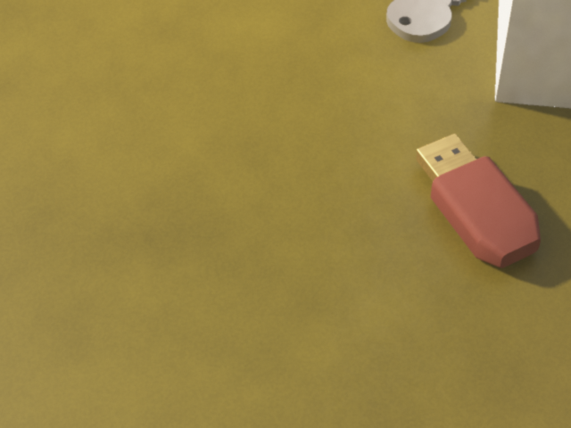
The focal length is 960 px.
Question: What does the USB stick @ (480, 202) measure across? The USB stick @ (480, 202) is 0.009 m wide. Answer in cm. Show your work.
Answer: True size = 0.9 cm (your figure)
No estimate is needed, so the answer is 0.9 cm.
